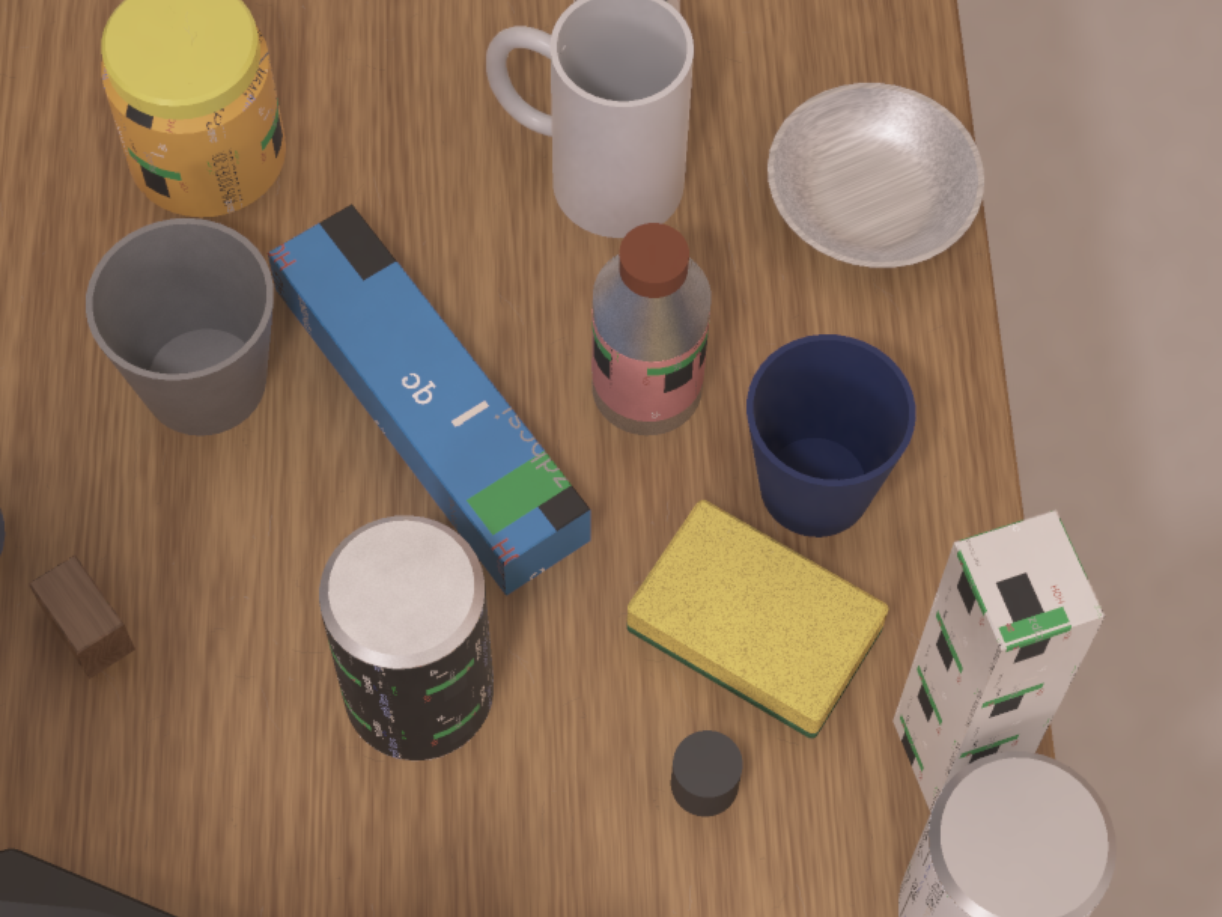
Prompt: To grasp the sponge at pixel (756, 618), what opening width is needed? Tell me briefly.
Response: The sponge at pixel (756, 618) has a width of 0.069 m.

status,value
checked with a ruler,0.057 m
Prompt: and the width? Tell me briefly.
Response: The span of the sponge at pixel (756, 618) from edge to edge is 0.057 m.

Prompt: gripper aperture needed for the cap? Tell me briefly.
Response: The cap has a width of 0.025 m.

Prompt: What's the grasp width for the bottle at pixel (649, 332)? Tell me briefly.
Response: The true width of the bottle at pixel (649, 332) is 0.042 m.

